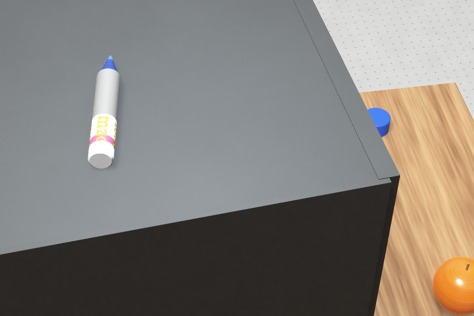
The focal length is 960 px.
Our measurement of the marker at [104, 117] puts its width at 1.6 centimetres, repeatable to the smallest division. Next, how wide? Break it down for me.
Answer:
Actual size ≈ 1.6 cm (from the question)
Answer: 1.6 cm
